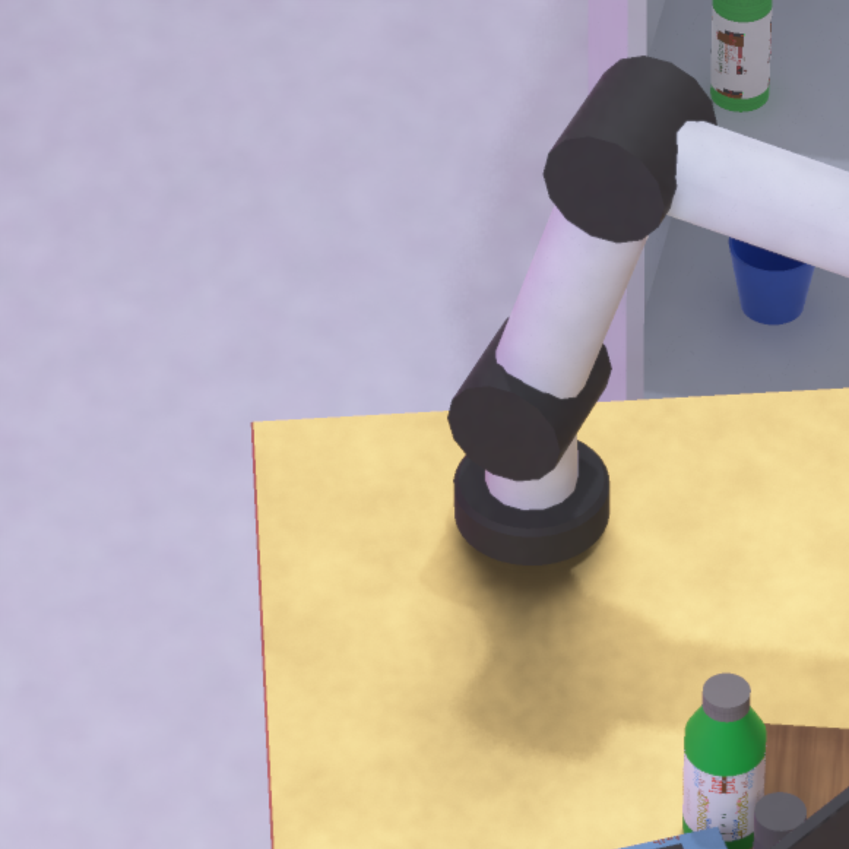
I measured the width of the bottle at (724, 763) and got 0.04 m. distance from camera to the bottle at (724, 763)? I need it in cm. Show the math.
Physical span ≈ 4.0 cm, as given
Endpoints: (684, 763), (765, 766)
Span in pixels = √((765 − 684)² + (766 − 763)²) = 81 px
Focal length ≈ 4260 px
Depth = focal length × physical span ÷ span in pixels = 4260 × 4.0 ÷ 81 = 210.4 cm
